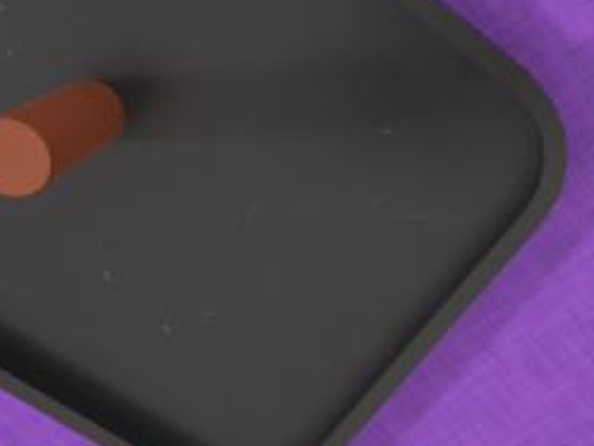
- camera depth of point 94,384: 29.8cm
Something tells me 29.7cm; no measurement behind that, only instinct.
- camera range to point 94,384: 29.8cm
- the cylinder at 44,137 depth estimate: 21cm
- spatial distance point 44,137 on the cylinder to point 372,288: 11.5cm
